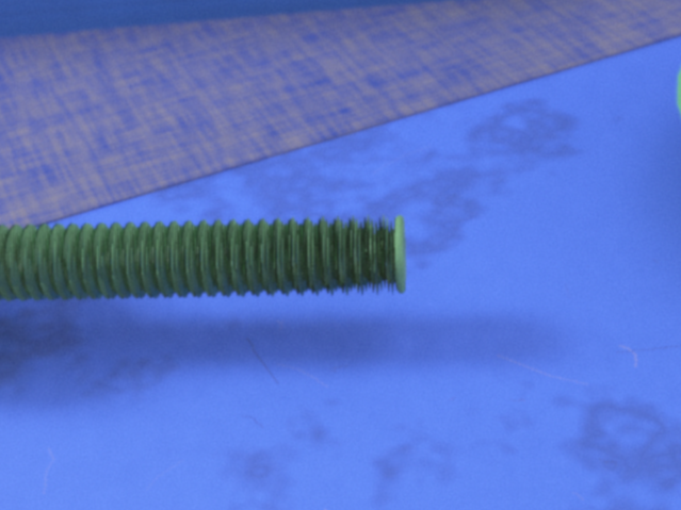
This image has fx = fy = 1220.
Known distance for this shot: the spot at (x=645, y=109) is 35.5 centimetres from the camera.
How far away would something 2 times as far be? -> 71 centimetres
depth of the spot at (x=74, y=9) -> ~41.9 centimetres
